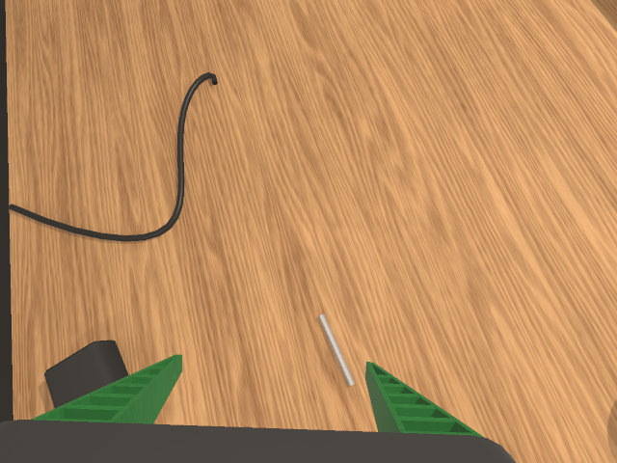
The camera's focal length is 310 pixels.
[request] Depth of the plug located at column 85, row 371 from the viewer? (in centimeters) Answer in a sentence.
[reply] The distance between the lens and the plug located at column 85, row 371 is 20.2 centimeters.
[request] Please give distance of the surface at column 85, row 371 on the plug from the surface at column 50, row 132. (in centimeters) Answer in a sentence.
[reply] The Euclidean distance from the surface at column 85, row 371 on the plug to the surface at column 50, row 132 measures 22 centimeters.
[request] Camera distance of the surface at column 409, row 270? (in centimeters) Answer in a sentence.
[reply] Measured from the camera, the surface at column 409, row 270 is 22.7 centimeters away.
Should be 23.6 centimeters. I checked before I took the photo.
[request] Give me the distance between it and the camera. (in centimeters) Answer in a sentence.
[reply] The camera is separated from the surface at column 409, row 270 by 23.6 centimeters.
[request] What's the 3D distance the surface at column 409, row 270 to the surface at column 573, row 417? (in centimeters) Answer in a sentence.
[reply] The segment joining the surface at column 409, row 270 and the surface at column 573, row 417 has a length of 13.4 centimeters.
